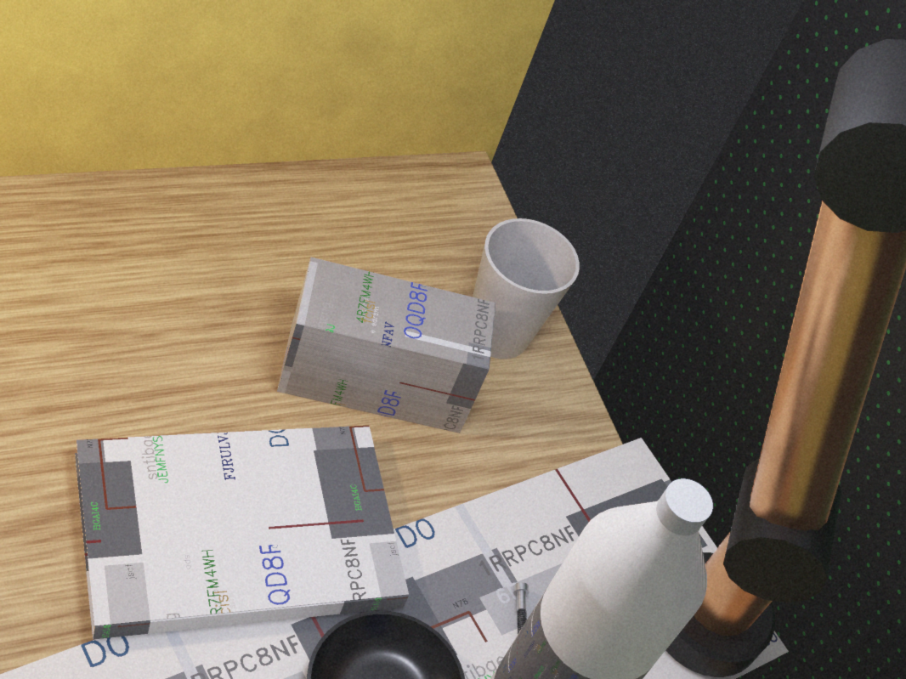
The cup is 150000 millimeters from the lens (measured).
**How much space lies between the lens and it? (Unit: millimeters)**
It looks closer to 1293 millimeters, so I'd double-check that 150000 millimeters.

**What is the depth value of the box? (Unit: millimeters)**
1146 millimeters.

